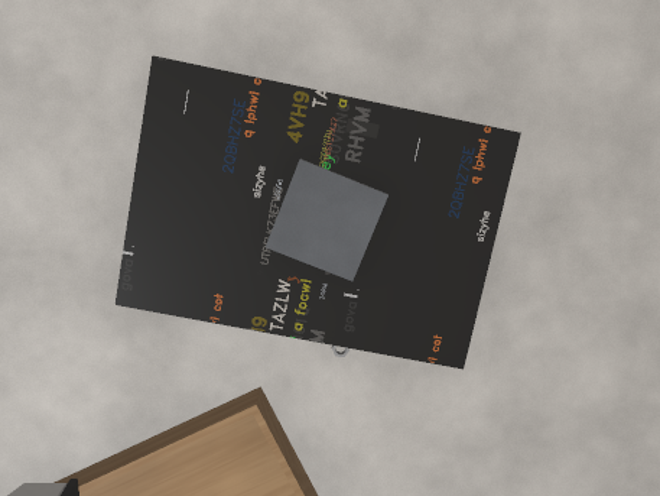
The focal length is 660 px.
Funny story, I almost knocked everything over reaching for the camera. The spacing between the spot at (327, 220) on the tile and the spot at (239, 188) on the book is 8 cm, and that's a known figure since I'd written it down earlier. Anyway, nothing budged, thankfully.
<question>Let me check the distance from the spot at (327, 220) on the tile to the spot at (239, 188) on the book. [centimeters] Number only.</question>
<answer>8</answer>
